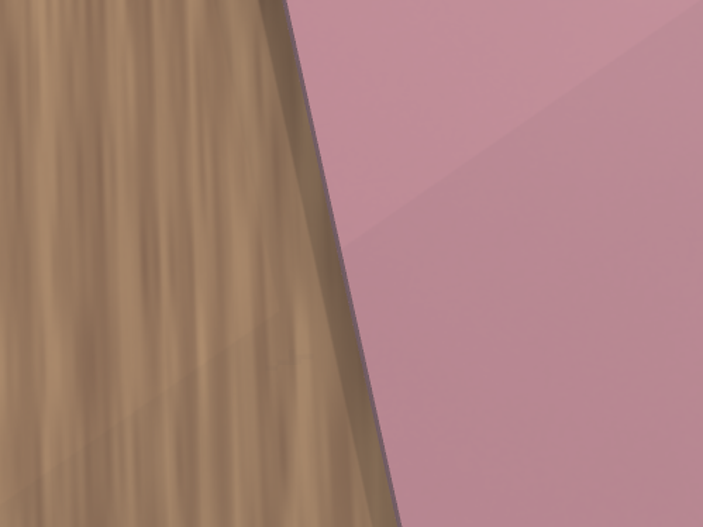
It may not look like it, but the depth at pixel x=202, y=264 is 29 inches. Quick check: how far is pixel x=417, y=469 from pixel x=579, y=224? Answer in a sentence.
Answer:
The Euclidean distance from pixel x=417, y=469 to pixel x=579, y=224 measures 1.6 inches.
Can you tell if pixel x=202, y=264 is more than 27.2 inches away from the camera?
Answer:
Yes.
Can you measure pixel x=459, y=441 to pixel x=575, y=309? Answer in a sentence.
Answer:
As the crow flies, pixel x=459, y=441 to pixel x=575, y=309 is 1 inch.
